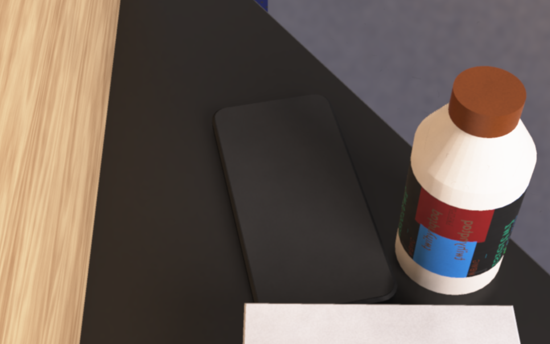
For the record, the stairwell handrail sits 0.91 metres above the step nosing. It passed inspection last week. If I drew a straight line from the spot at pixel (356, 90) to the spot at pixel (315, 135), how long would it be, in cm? Around 61.3 centimeters
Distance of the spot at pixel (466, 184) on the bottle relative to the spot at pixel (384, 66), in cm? Around 65.7 centimeters
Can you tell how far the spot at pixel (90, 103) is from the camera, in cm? Around 45.7 centimeters
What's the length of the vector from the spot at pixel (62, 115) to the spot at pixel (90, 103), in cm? Around 7.1 centimeters
